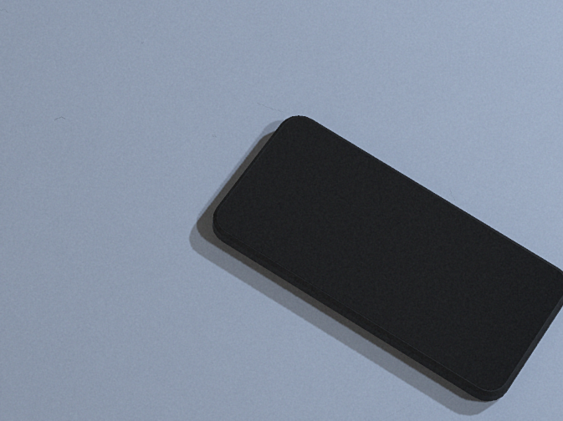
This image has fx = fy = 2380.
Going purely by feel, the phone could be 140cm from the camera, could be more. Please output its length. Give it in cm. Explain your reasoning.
Depth ≈ 98.0 cm
Opposite edges: (247, 166), (536, 345)
Apparent size = sqrt((536 - 247)^2 + (345 - 166)^2) = 340 px
Actual size = depth * apparent size / focal length = 98.0 * 340 / 2380 = 14.0 cm
